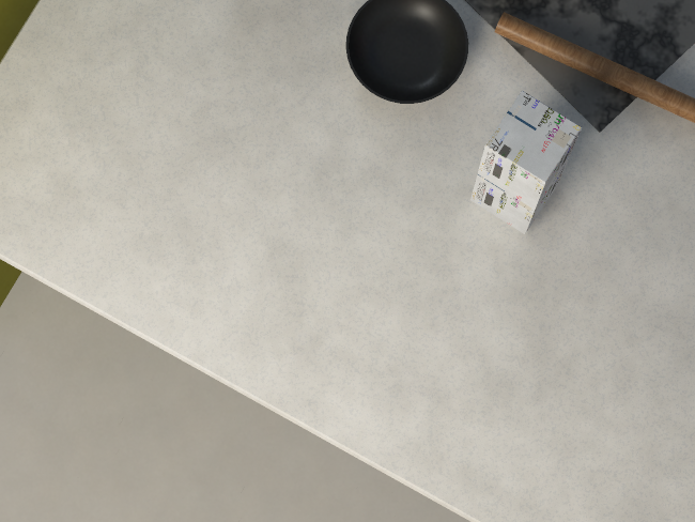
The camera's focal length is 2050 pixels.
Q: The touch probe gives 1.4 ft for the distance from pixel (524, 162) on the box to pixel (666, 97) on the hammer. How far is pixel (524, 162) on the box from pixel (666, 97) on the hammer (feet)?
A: 1.4 ft.
